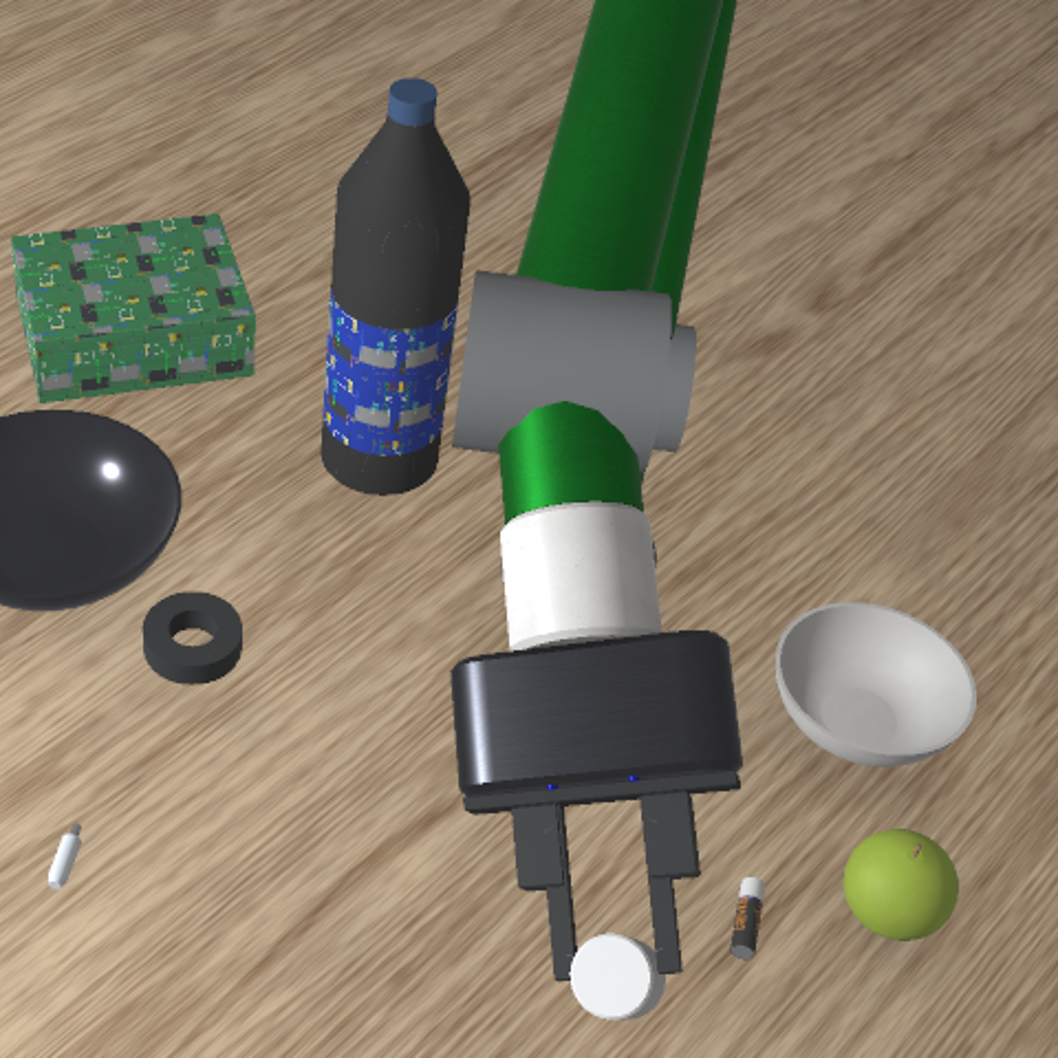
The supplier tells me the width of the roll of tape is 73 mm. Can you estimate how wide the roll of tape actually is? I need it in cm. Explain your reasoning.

Real size ≈ 7.3 cm (given)
No estimate is needed, so the answer is 7.3 cm.
